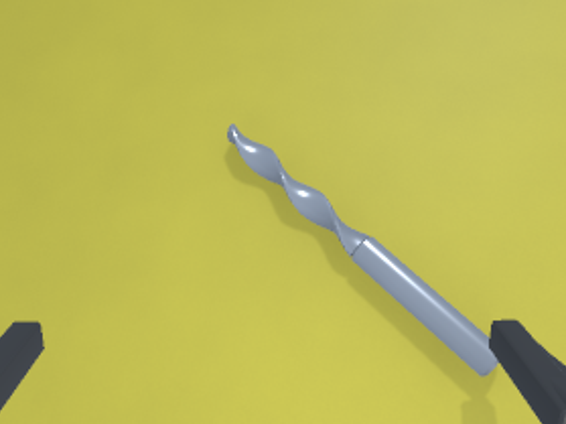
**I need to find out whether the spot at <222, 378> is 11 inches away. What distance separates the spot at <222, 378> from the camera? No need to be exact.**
Estimated at 5 inches.

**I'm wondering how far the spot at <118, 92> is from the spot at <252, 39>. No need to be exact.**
About 2 inches apart.

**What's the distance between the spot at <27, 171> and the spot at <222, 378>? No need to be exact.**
4 inches or so.

